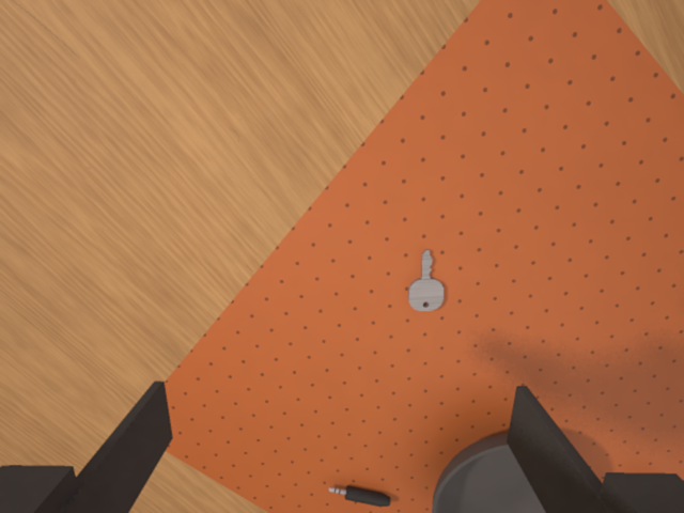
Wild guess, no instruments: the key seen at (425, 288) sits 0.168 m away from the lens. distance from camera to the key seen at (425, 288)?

0.227 m

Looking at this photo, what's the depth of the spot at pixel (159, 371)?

0.251 m

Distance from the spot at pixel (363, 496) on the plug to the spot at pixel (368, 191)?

0.232 m

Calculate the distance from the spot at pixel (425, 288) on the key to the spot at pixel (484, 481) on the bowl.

0.17 m

